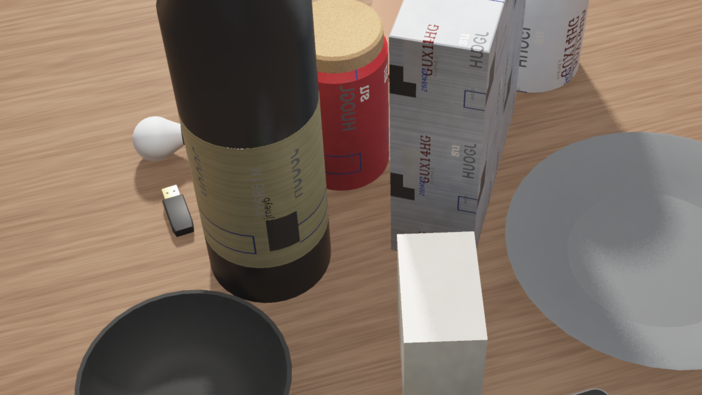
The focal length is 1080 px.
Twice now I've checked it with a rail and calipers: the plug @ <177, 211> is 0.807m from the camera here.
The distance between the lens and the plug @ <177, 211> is 0.807m.
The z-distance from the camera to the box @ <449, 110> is 0.666m.
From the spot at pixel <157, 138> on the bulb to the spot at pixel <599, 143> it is 0.336m.
